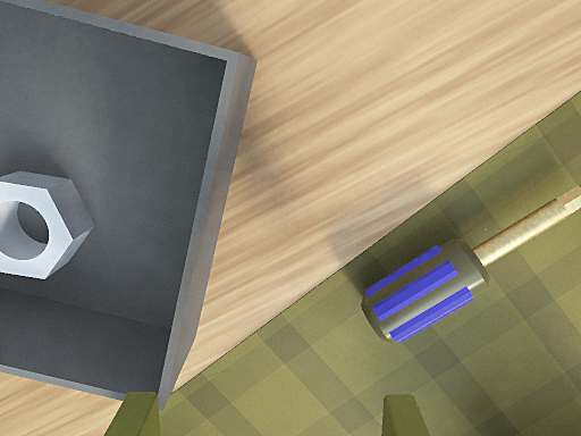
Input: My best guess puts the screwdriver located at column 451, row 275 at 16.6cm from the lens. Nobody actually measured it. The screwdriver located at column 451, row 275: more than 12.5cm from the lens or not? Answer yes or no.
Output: Yes
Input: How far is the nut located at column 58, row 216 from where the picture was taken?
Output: 18.9cm
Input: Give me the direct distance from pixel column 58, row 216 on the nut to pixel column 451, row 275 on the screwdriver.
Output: 15.7cm
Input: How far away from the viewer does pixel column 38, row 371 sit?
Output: 17.5cm
